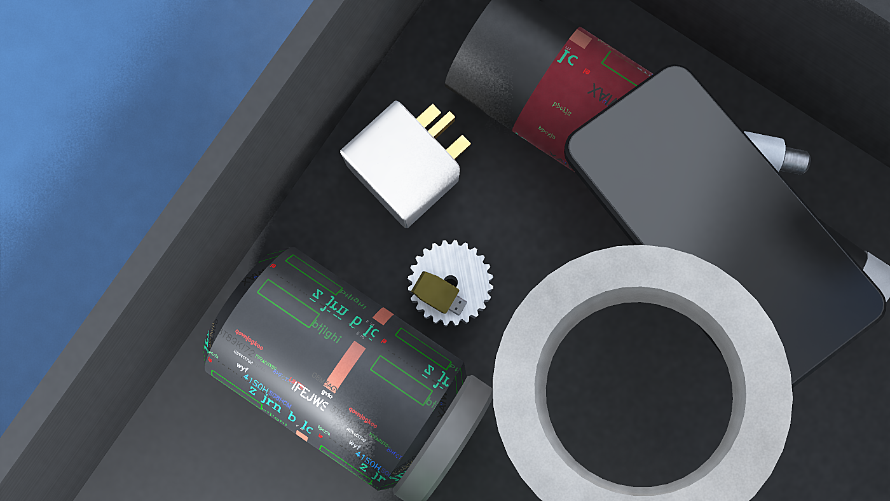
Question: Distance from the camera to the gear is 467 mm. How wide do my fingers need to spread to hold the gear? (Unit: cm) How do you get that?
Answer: Distance ≈ 46.7 cm (as stated)
Endpoints: (421, 311), (477, 256)
Span in pixels = √((477 − 421)² + (311 − 256)²) = 78 px
Focal length ≈ 950 px
Physical span = distance × span in pixels ÷ focal length = 46.7 × 78 ÷ 950 = 3.8 cm
